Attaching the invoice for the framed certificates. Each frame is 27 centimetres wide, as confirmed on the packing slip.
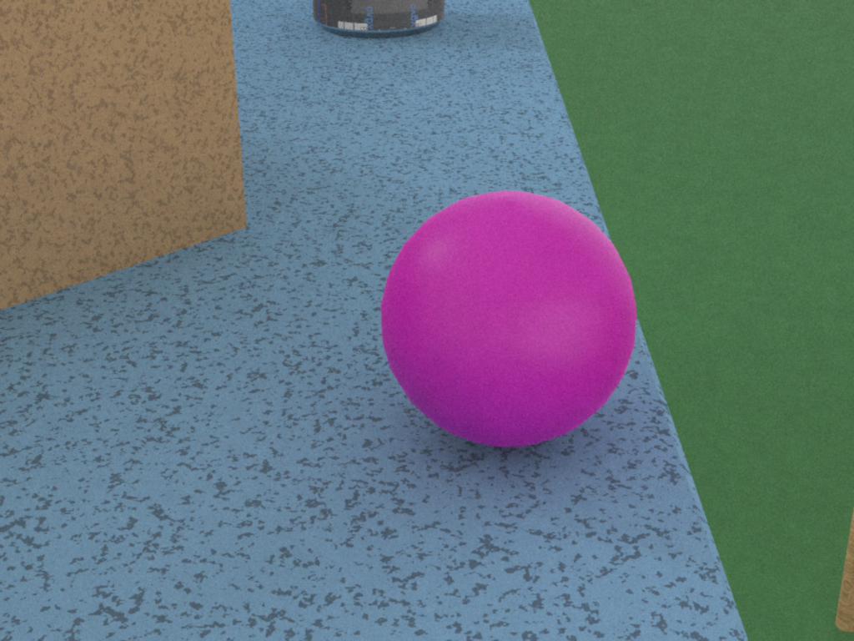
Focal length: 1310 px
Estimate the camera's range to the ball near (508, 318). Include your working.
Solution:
Physical size ≈ 5.5 cm
Edges: (399, 384), (617, 253)
Size in pixels = sqrt((617 - 399)^2 + (384 - 253)^2) = 254 px
Depth = focal length * physical size / size in pixels = 1310 * 5.5 / 254 = 28.4 cm
